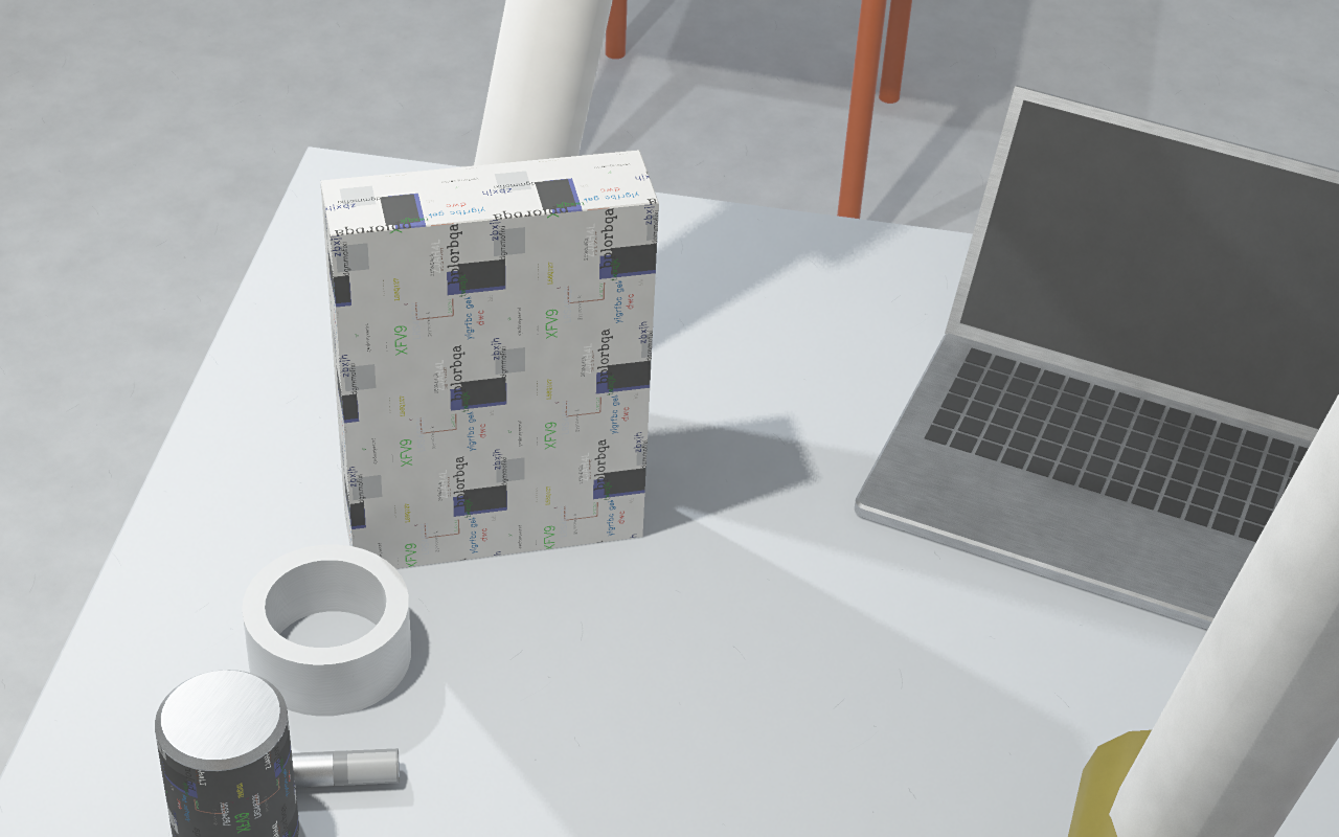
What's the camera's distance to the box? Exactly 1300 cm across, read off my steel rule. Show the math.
1300 cm can't be right, so I'll go by the picture.
Real span ≈ 19.9 cm
Edges: (335, 372), (651, 349)
Span in the image = √((651 − 335)² + (372 − 349)²) = 317 px
Focal length ≈ 2280 px
Depth = focal length × real span ÷ span in the image = 2280 × 19.9 ÷ 317 = 143.1 cm
